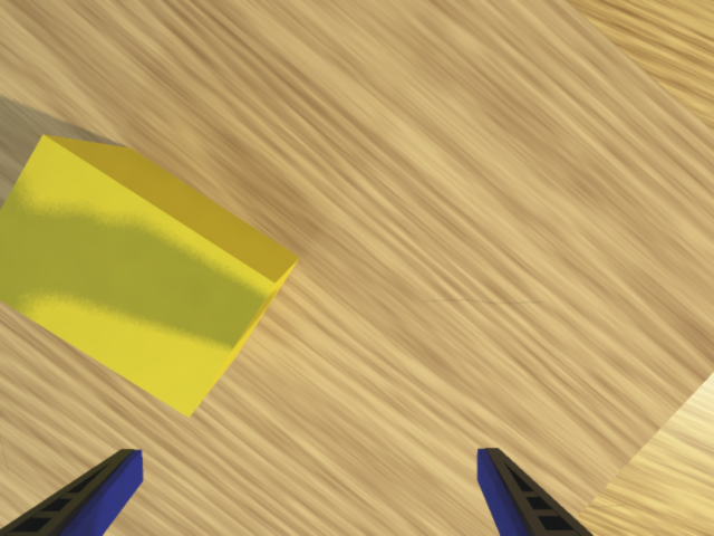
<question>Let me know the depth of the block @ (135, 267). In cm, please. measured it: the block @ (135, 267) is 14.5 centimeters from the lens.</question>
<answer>14.5</answer>
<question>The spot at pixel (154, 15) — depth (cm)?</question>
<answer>18.8</answer>
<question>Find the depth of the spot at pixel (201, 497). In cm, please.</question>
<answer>20.8</answer>
